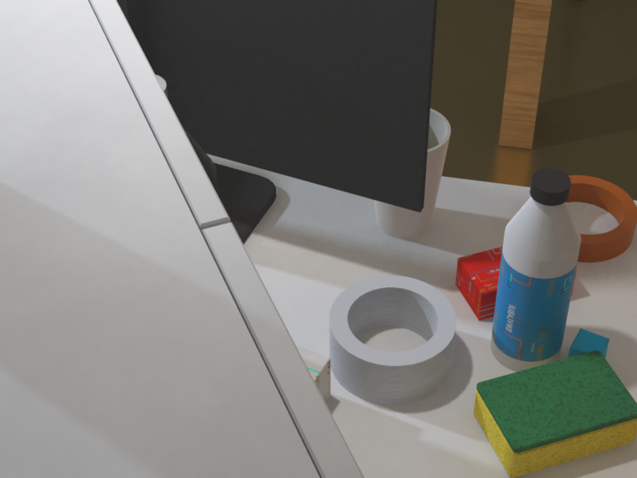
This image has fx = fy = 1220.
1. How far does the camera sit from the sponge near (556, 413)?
95.6 centimeters
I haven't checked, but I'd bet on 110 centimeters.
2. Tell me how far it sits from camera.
95.6 centimeters
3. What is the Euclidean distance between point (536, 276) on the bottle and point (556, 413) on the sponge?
10.8 centimeters
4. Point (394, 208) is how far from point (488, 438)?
25.6 centimeters
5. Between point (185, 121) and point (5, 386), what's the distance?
65.2 centimeters
